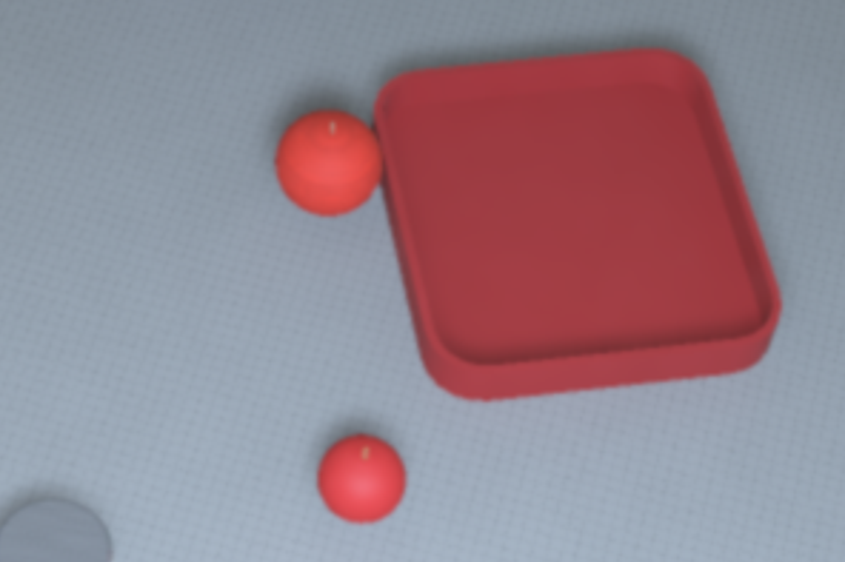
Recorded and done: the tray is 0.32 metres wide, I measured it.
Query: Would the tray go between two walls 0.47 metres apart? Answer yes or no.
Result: yes
